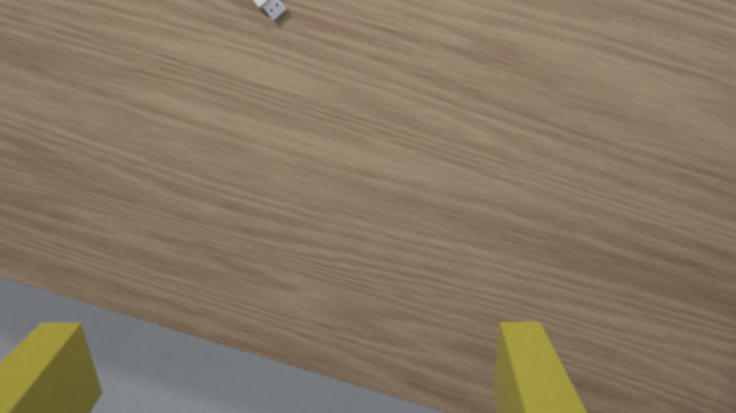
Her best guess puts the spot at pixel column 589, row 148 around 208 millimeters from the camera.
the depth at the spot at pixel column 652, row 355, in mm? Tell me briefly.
Roughly 422 millimeters.
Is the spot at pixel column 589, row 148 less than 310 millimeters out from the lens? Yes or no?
no
